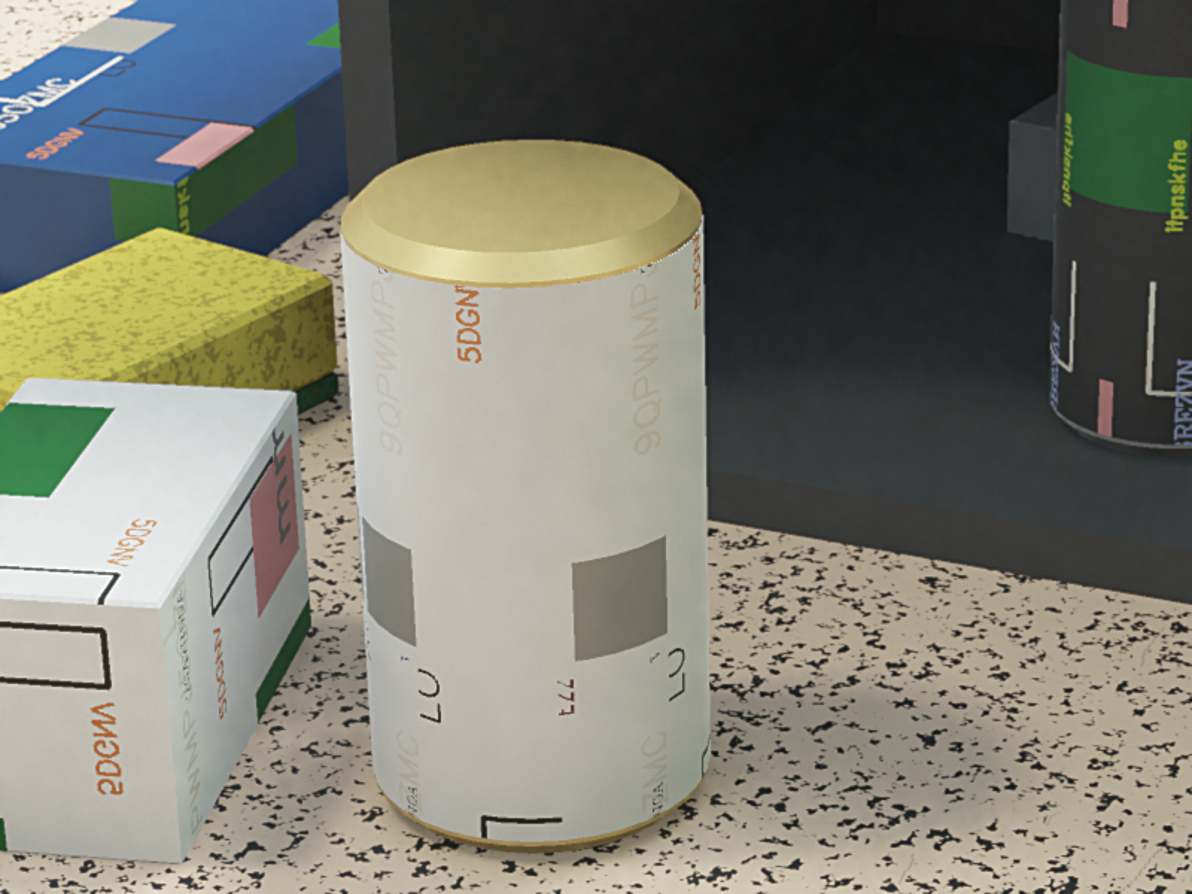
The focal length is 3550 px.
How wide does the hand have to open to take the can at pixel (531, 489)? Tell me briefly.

Maybe 65 mm.

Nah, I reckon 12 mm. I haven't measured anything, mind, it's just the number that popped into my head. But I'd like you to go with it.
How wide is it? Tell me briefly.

Maybe 65 mm.

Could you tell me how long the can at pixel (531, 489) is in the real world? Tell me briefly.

Roughly 134 mm at its longest.

